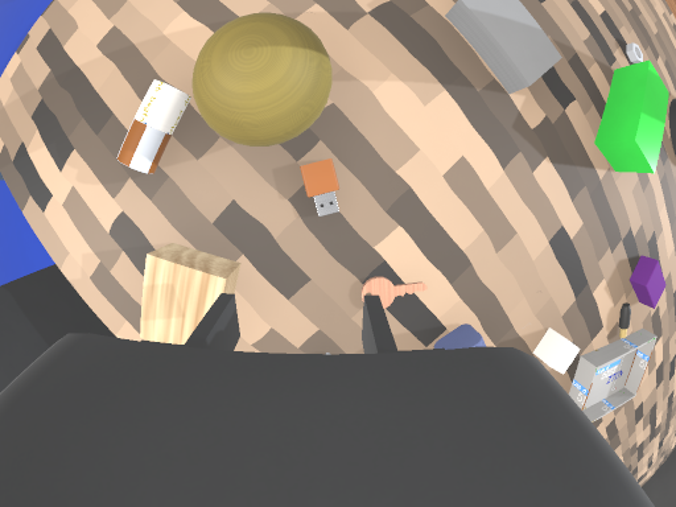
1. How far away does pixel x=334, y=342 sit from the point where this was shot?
roughly 19 cm
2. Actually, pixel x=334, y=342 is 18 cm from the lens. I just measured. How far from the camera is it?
18 cm
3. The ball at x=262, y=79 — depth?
roughly 9 cm
